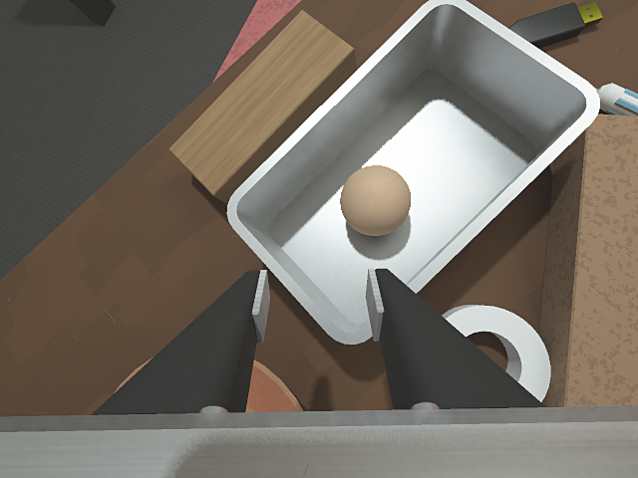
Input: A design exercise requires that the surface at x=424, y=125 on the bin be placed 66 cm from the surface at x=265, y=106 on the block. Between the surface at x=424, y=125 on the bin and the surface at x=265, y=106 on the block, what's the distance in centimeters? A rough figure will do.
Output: approx 10 cm
